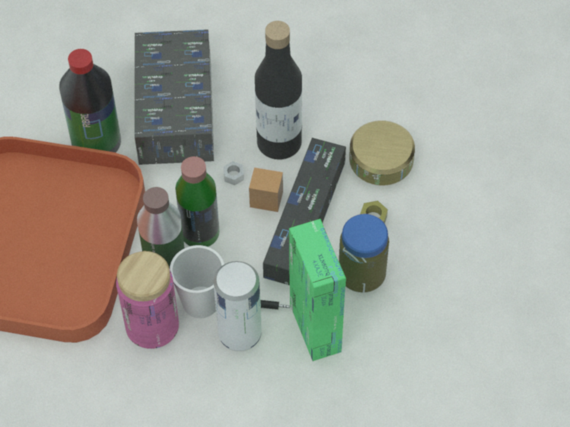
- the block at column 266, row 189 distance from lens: 1.88 m
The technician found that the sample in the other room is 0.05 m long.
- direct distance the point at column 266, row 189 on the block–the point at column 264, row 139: 0.08 m
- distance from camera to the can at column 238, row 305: 1.71 m
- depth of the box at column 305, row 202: 1.88 m
